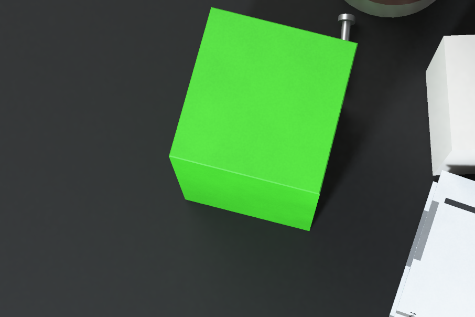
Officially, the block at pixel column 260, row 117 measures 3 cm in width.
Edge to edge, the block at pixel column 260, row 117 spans 3 cm.
